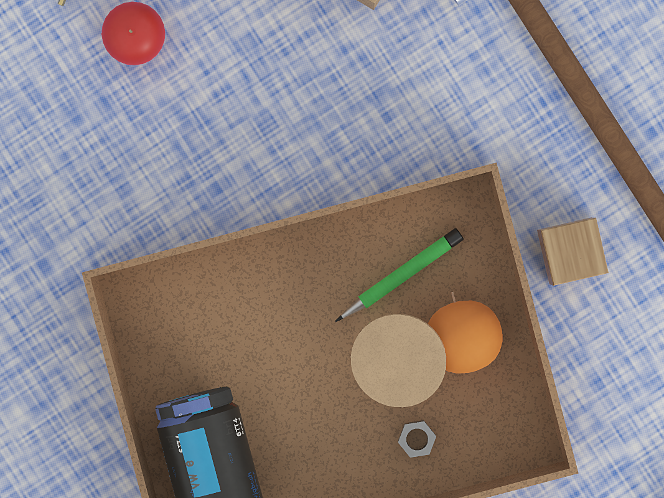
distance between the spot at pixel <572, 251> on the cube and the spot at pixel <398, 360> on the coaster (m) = 0.19
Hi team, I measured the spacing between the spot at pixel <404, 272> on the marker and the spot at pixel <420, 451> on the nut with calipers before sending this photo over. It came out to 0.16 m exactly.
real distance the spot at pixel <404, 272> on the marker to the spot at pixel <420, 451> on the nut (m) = 0.16
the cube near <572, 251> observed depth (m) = 2.42
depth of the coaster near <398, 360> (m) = 2.41
